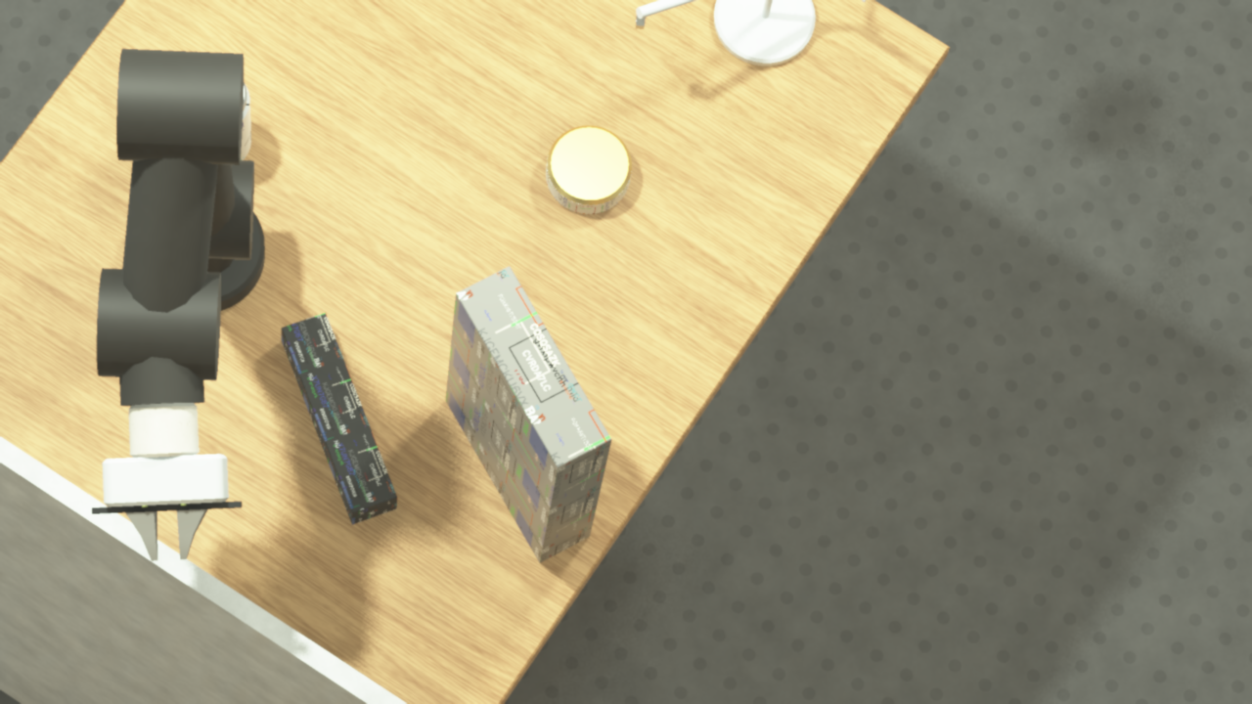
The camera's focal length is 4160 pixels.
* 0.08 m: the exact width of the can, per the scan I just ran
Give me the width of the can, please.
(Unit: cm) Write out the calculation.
True size = 8.0 cm (your figure)
No estimate is needed, so the answer is 8.0 cm.
